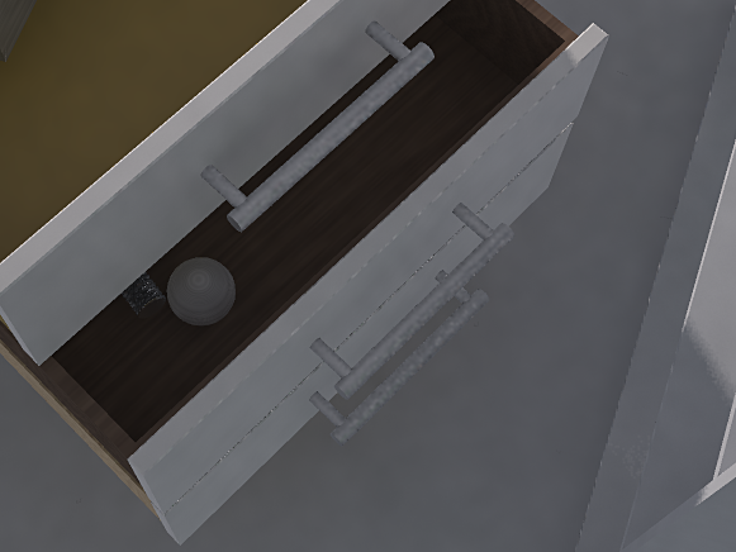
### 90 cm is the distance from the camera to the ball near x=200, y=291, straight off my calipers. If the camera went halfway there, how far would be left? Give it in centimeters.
45

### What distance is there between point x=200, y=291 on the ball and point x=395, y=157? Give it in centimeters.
19.1

